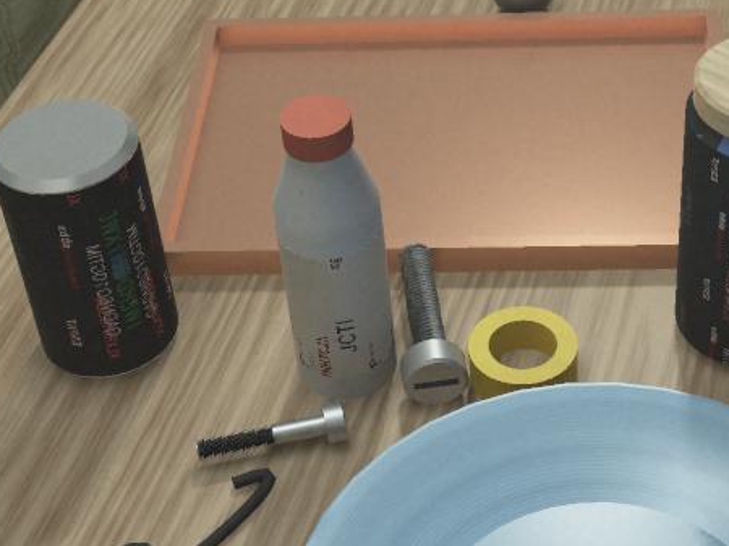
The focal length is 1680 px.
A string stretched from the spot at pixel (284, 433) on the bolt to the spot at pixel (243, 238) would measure 14.8 cm.
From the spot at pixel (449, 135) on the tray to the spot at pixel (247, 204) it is 11.9 cm.
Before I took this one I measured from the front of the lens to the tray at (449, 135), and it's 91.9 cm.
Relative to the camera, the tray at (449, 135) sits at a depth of 91.9 cm.
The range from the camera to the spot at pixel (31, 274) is 76.8 cm.
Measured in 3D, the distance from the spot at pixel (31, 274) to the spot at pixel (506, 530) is 24.3 cm.
